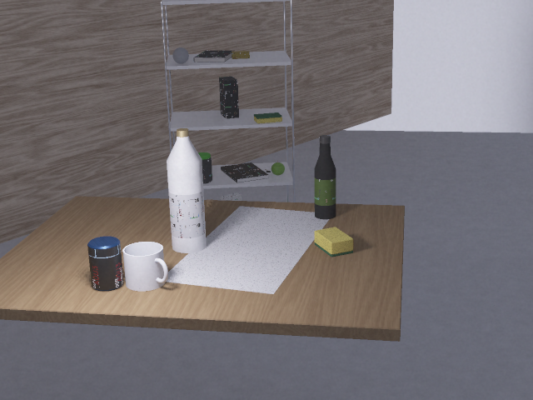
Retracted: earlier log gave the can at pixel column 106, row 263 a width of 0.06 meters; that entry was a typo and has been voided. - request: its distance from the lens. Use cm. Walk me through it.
True span ≈ 7.3 cm
Edges: (89, 265), (121, 262)
Apparent span = sqrt((121 - 89)^2 + (265 - 262)^2) = 32 px
Focal length ≈ 840 px
Depth = focal length * true span / apparent span = 840 * 7.3 / 32 = 191.6 cm
